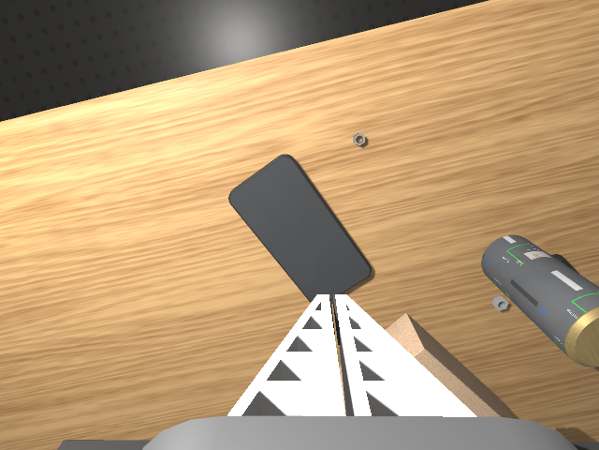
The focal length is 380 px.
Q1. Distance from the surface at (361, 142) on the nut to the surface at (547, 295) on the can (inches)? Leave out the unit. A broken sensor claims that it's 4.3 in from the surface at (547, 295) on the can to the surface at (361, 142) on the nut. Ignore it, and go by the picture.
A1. 7.6

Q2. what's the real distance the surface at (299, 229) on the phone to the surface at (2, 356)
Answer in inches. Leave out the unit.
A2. 14.3

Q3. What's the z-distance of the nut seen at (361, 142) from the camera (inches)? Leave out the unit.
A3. 13.3

